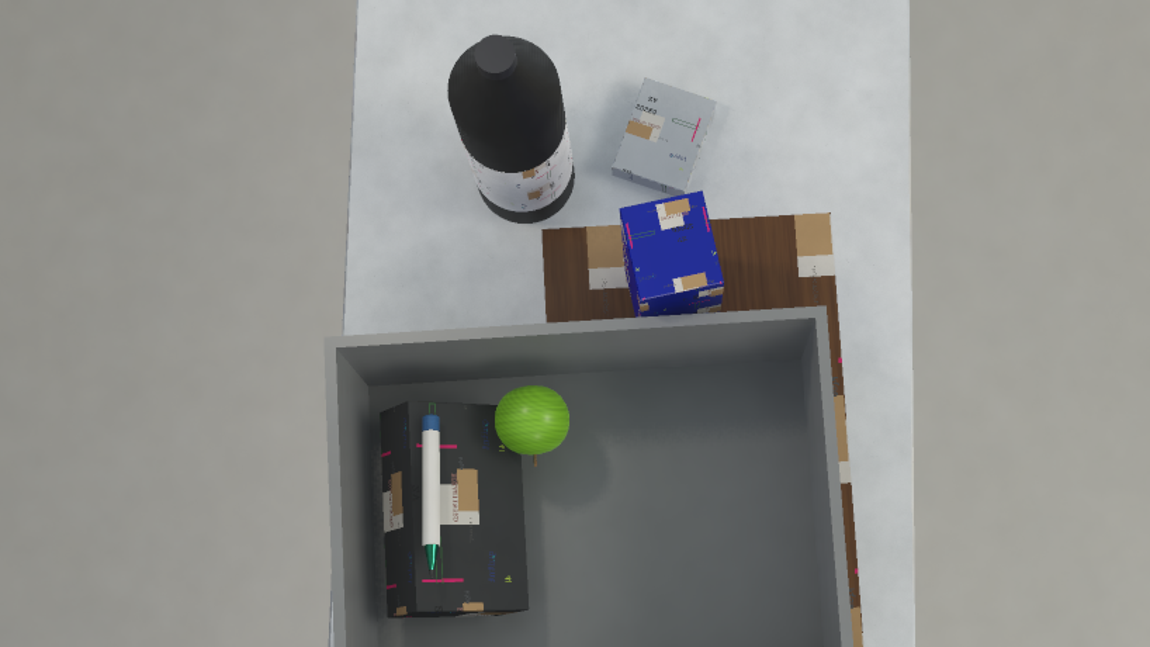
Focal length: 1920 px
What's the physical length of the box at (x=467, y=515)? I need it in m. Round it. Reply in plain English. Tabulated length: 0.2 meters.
I'll go with the given 0.2 meters.
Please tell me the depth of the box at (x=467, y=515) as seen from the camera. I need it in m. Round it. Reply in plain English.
The camera is 1.8 meters from the box at (x=467, y=515).
